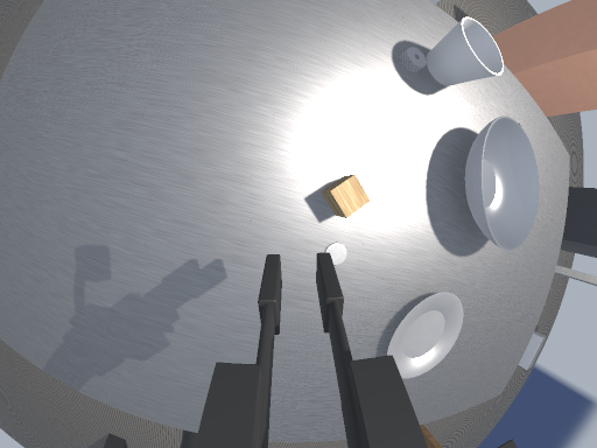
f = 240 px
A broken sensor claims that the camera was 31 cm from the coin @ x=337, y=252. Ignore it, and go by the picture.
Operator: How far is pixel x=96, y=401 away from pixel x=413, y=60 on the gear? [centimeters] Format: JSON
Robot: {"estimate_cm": 228.3}
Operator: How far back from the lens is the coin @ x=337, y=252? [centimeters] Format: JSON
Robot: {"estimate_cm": 26.6}
